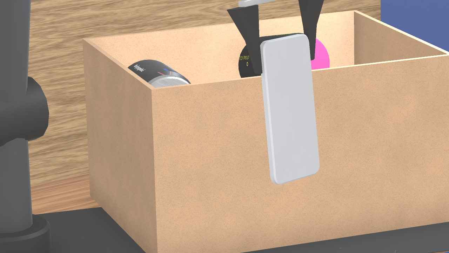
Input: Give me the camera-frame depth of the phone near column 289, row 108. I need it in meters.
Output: 1.75
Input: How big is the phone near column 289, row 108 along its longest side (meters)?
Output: 0.14
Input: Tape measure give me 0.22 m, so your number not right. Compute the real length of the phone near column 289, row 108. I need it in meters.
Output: 0.22
